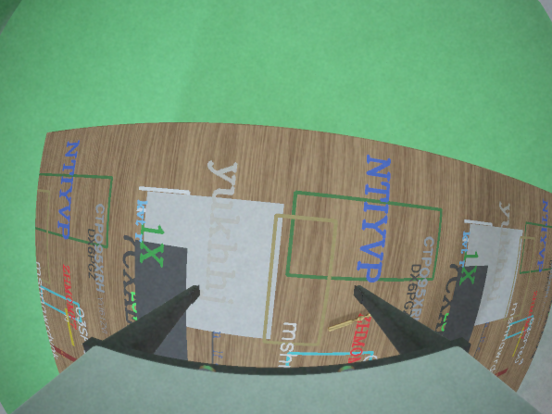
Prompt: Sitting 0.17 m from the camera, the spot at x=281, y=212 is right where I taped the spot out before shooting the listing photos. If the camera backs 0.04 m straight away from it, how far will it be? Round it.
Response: 0.21 m

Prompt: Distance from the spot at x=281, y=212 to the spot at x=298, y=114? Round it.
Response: 0.72 m

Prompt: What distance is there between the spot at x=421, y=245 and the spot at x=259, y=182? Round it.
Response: 0.14 m

